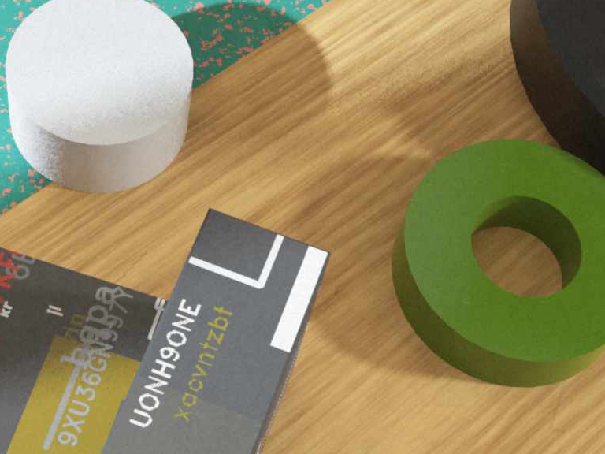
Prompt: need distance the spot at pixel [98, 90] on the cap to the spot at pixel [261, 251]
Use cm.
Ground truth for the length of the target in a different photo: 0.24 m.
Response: 9.8

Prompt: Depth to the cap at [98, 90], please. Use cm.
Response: 39.8

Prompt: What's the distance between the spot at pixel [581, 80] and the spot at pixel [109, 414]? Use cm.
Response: 16.6

